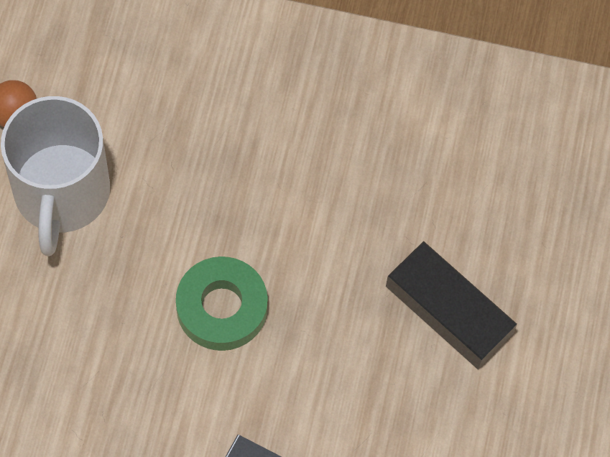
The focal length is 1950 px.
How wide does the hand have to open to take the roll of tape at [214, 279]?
For the roll of tape at [214, 279], the width is 0.07 m.
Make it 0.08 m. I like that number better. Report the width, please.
The roll of tape at [214, 279] has a width of 0.07 m.
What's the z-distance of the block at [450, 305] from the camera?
The depth at the block at [450, 305] is 1.51 m.
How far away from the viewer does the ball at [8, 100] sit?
Measured from the camera, the ball at [8, 100] is 1.56 m away.
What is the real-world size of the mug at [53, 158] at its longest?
The true length of the mug at [53, 158], not its pixel size, is 0.11 m.
